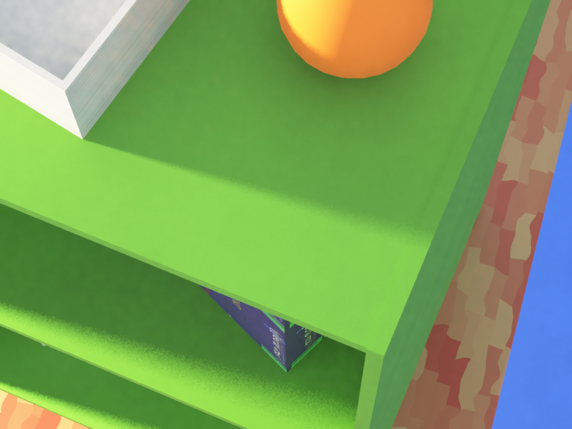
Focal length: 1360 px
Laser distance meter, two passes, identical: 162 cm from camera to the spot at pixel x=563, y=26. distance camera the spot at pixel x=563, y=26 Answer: 162 cm
